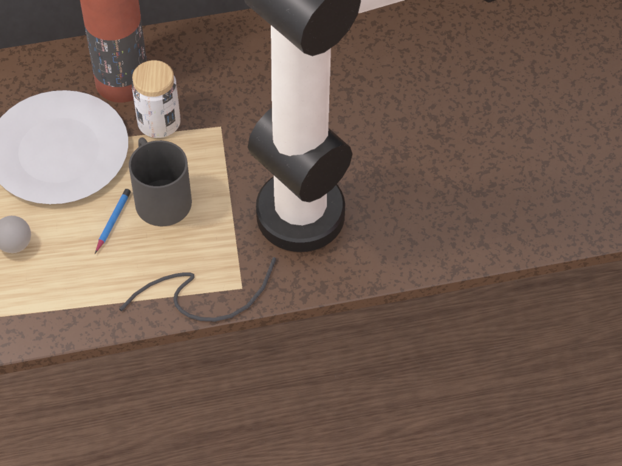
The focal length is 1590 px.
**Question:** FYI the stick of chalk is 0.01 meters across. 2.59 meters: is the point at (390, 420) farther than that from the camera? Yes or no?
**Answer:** yes

